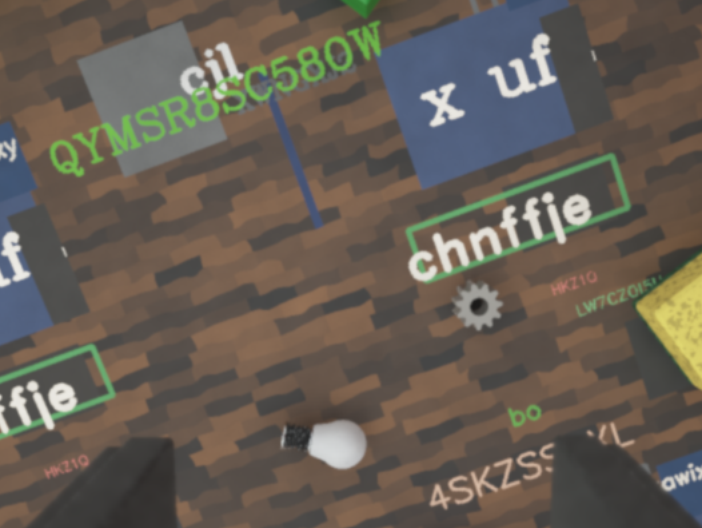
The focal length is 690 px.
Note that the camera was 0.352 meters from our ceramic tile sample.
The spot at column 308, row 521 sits 0.419 meters from the camera.
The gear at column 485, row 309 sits 0.393 meters from the camera.
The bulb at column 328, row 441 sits 0.389 meters from the camera.
